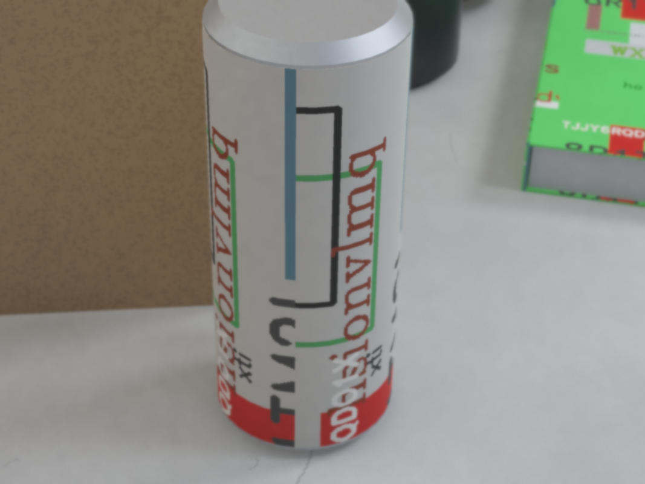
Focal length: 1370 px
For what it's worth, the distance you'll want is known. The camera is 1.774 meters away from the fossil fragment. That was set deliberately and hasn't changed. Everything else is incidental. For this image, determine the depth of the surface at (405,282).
The camera is 0.469 meters from the surface at (405,282).
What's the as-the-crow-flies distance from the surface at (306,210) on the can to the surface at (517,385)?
About 0.116 meters.
